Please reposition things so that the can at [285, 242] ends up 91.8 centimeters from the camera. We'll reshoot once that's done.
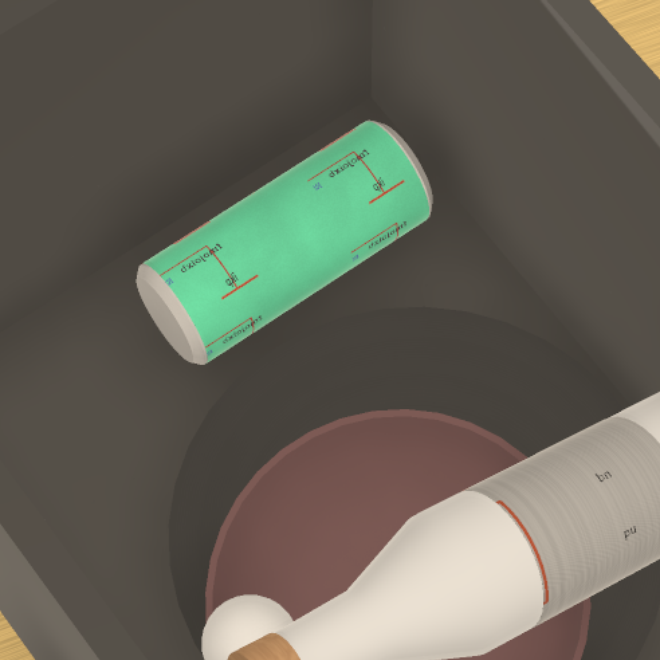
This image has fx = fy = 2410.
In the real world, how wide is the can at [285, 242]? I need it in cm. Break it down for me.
Depth ≈ 108.1 cm
Edges: (254, 192), (317, 289)
Span in pixels = √((317 - 254)² + (289 - 192)²) = 116 px
Physical span = depth × span in pixels / focal length = 108.1 × 116 / 2410 = 5.2 cm
